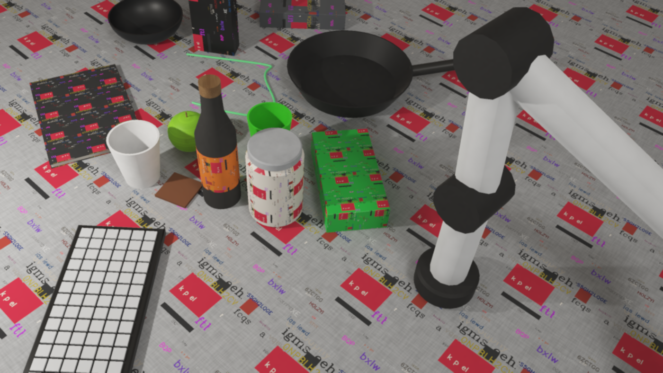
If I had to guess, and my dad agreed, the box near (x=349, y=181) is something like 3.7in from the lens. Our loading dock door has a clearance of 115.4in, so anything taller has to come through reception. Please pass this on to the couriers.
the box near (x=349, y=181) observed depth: 38.4in.
